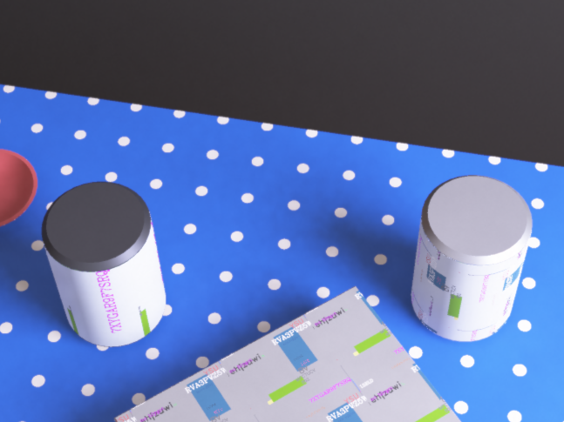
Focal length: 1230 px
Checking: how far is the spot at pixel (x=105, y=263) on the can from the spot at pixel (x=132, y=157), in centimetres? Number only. 20.5
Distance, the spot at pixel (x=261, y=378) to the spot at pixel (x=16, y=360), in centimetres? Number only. 19.1
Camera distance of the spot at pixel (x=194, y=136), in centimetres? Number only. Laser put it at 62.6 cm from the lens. 62.6
